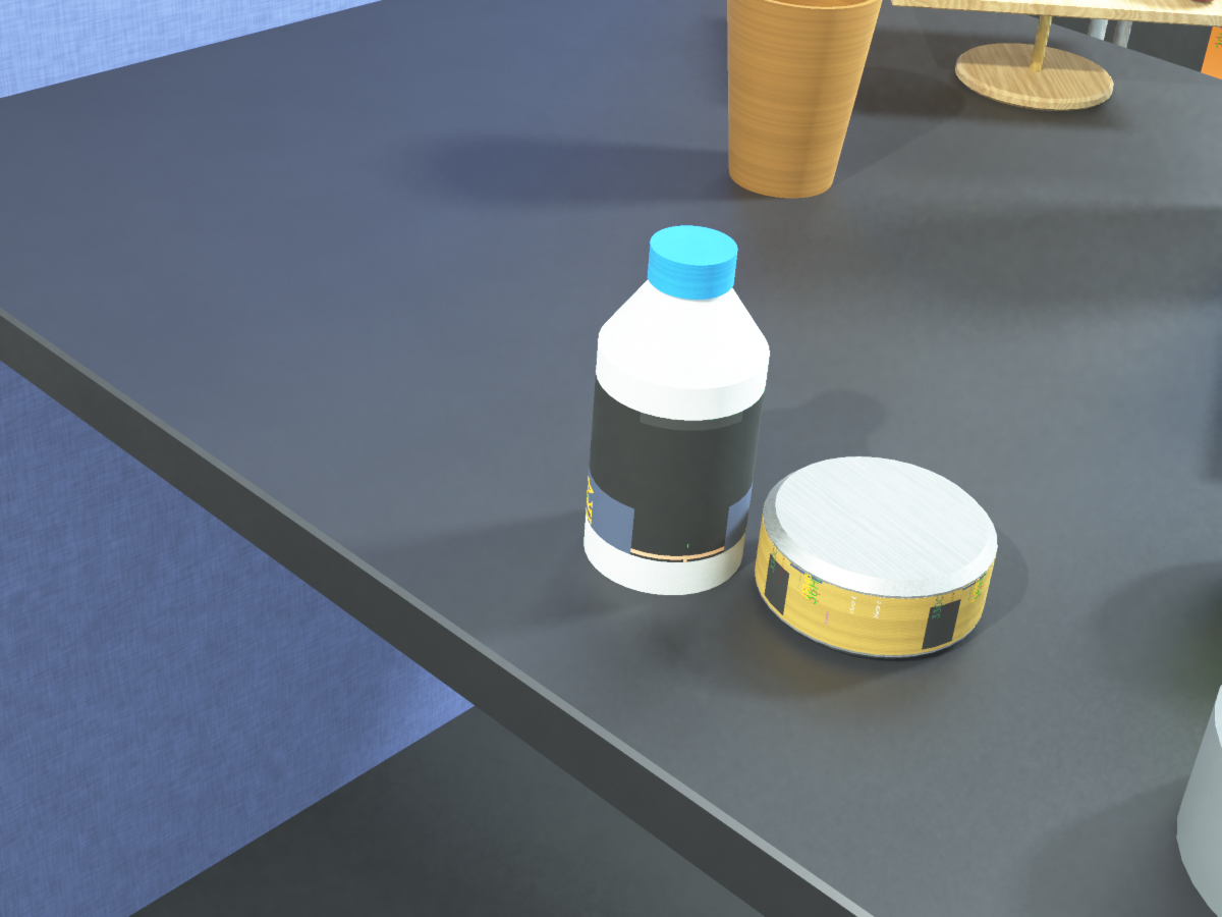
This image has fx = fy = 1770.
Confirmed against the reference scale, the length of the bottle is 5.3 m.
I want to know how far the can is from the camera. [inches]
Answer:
Roughly 24.4 inches
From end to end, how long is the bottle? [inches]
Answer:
About 5.3 inches, going by the photo. Is 5.3 m a typo?
